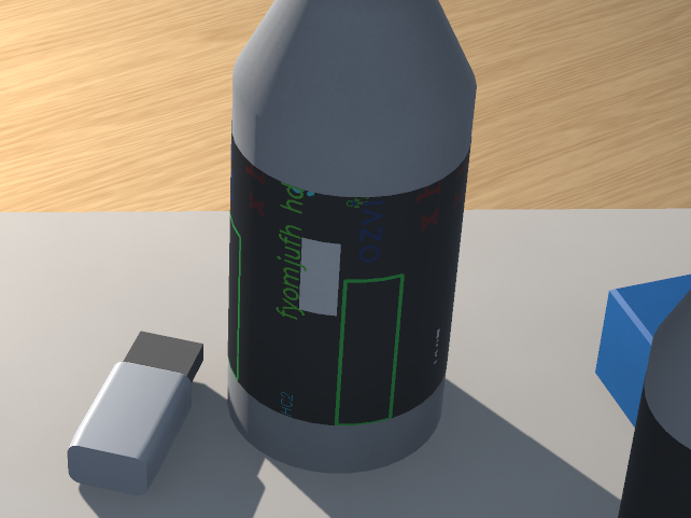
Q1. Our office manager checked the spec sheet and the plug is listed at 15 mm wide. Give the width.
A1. 15 mm

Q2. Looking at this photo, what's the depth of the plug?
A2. 297 mm

